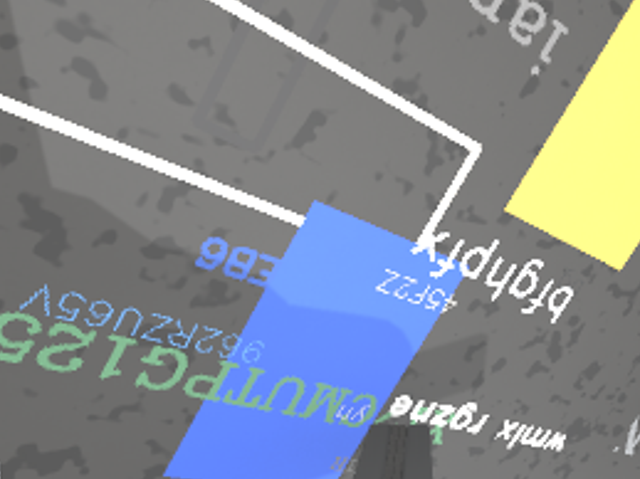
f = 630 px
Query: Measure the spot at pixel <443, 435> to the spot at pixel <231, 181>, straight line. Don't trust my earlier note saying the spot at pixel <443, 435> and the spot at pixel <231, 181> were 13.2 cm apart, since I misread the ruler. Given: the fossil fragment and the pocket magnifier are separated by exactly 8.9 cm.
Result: The straight-line distance between the spot at pixel <443, 435> and the spot at pixel <231, 181> is 8.2 cm.
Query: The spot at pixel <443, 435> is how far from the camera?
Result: In camera coordinates, the spot at pixel <443, 435> has a depth of 14.9 cm.
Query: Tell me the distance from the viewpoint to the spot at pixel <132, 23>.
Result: The spot at pixel <132, 23> is at a depth of 9.6 cm.
